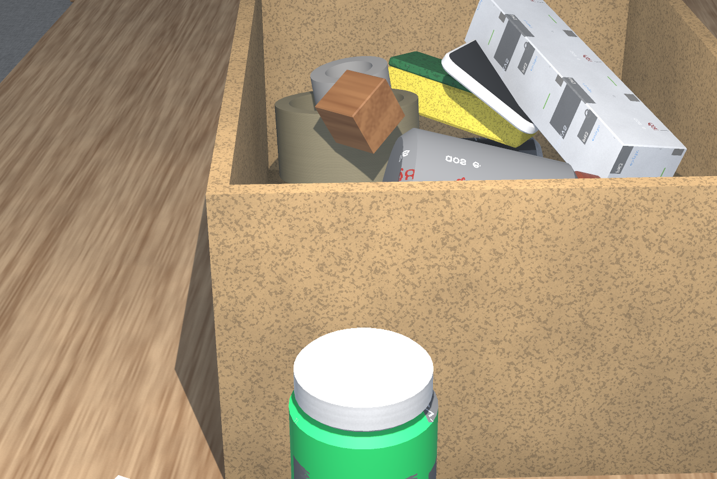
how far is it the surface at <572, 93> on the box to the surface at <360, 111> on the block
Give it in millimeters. 130mm
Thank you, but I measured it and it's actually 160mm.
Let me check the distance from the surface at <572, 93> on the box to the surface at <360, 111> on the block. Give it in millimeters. 160mm
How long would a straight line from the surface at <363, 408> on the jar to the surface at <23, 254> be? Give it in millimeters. 580mm
